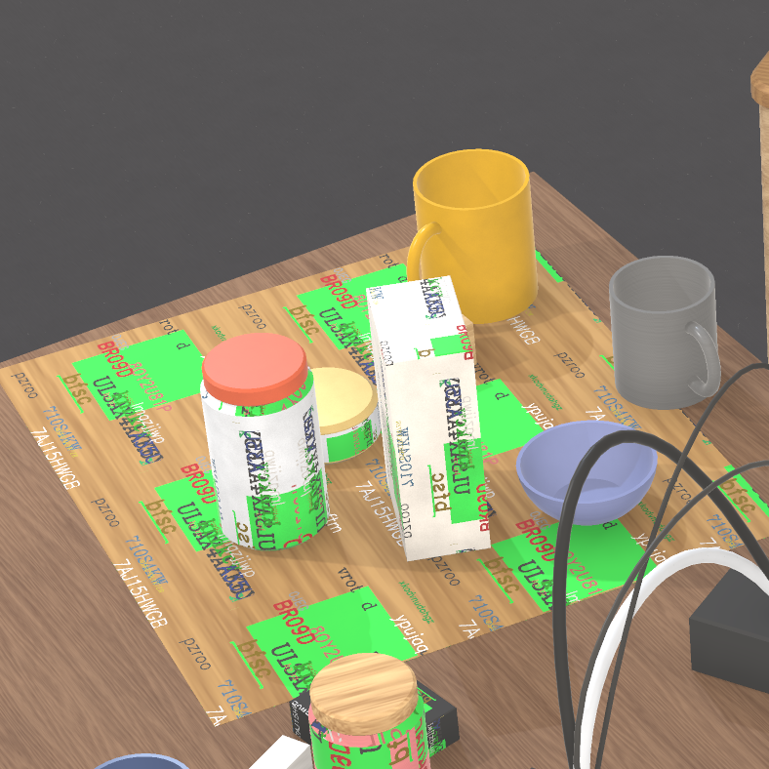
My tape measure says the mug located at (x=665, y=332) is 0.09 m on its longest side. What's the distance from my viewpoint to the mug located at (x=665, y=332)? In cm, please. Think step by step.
Physical size = 9.0 cm, as given
Edge pixels: (660, 255), (670, 409)
Size in the image = sqrt((670 - 660)^2 + (409 - 255)^2) = 154 px
Focal length: about 3570 px
Depth = focal length * physical size / size in the image = 3570 * 9.0 / 154 = 208.6 cm
